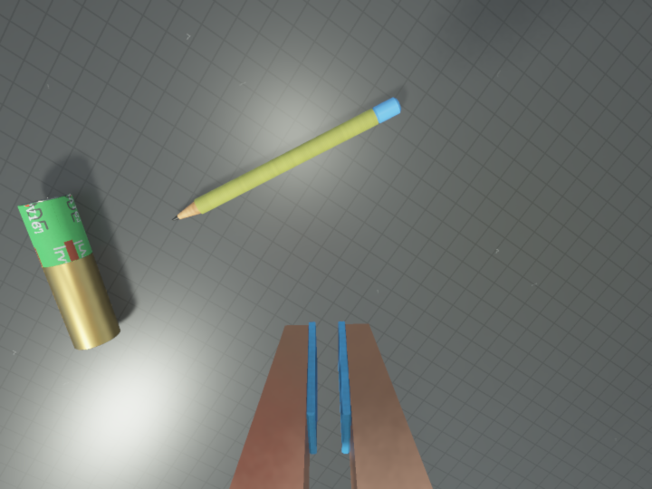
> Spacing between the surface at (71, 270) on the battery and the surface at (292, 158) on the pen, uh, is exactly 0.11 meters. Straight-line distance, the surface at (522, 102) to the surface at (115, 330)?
0.22 meters
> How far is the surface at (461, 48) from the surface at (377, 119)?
0.05 meters
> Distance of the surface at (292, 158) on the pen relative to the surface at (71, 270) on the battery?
0.11 meters
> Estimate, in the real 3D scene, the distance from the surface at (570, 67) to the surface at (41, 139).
0.24 meters
